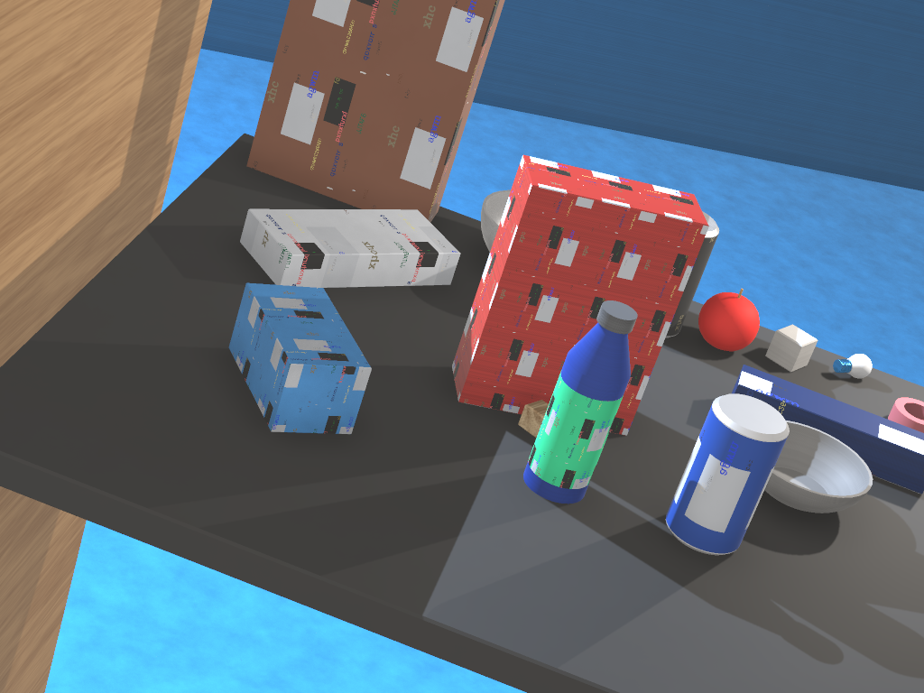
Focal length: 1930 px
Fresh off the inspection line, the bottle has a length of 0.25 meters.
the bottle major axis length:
0.25 meters.
